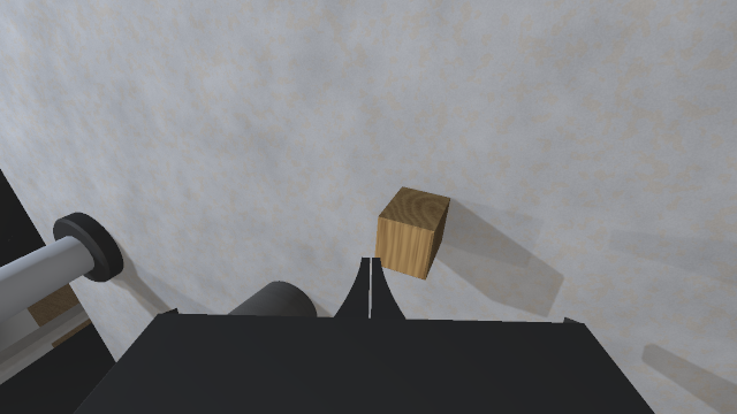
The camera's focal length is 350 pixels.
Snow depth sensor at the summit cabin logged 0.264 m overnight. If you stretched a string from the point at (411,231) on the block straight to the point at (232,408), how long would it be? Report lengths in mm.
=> ~136 millimeters
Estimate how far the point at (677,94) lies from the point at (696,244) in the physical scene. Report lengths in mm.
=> ~79 millimeters
